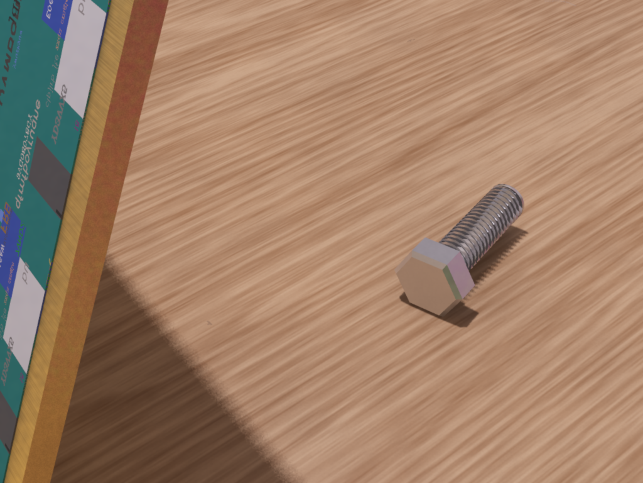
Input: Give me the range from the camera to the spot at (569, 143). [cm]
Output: It's about 46.4 centimeters away.
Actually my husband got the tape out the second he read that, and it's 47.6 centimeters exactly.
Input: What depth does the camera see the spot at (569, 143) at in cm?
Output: 47.6 centimeters, going by the figure you gave.
